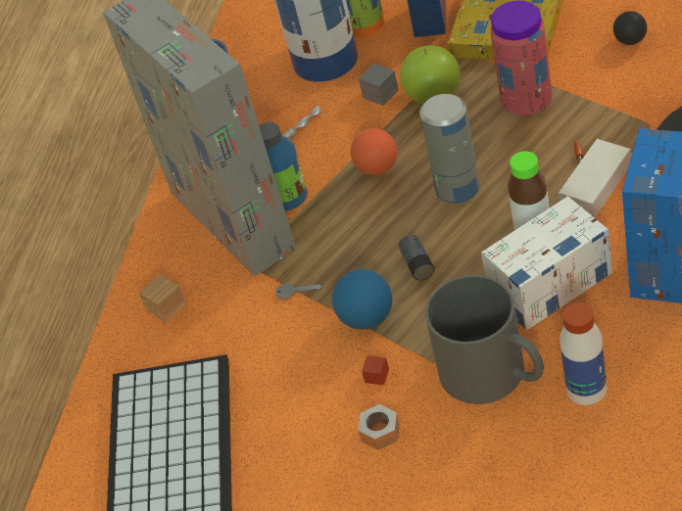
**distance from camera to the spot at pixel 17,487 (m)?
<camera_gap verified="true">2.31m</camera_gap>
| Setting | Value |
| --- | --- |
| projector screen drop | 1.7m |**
2.31m

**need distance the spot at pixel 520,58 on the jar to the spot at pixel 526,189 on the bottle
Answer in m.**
0.19m

